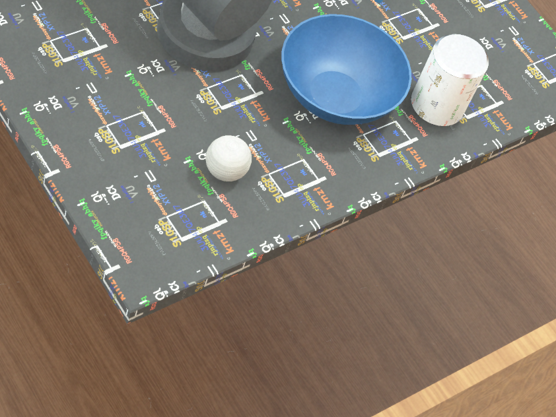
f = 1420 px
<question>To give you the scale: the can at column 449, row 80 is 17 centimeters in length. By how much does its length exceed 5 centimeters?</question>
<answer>12 centimeters</answer>
